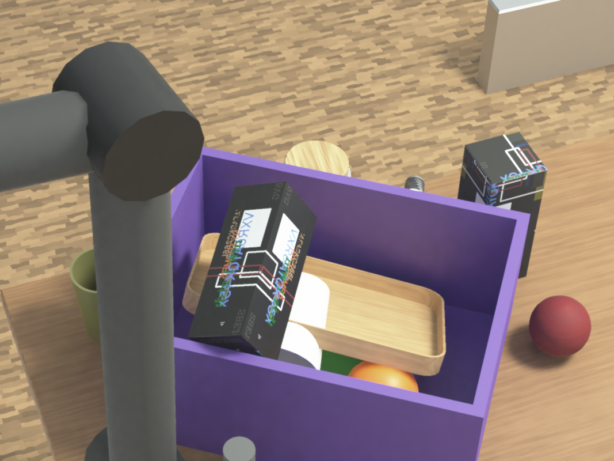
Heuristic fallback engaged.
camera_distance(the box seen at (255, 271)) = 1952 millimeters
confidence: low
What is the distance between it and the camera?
approximately 1541 millimeters

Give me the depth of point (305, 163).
approximately 1787 millimeters

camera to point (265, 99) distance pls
approximately 3037 millimeters

